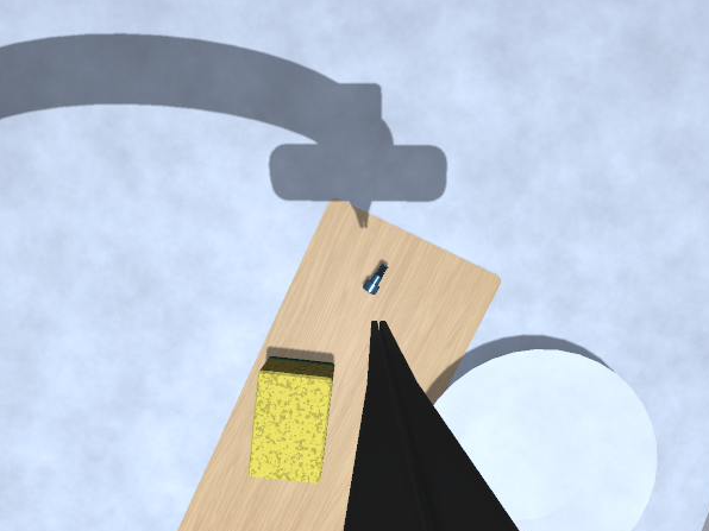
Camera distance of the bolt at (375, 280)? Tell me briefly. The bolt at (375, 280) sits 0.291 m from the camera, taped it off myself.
0.291 m, as you mentioned.
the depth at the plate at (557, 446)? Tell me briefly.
0.317 m from the camera.
